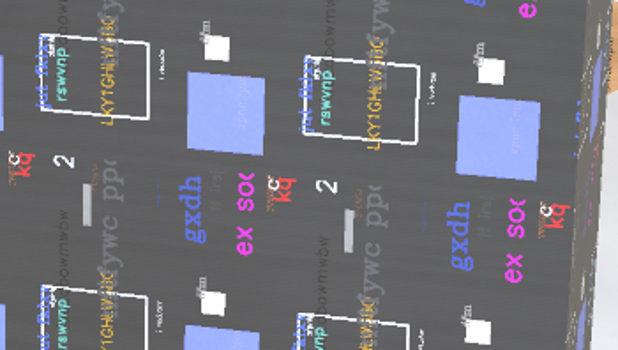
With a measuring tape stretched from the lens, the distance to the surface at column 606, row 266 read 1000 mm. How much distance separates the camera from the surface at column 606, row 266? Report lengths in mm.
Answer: 1000 mm
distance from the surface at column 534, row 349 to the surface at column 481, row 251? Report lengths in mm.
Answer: 29 mm
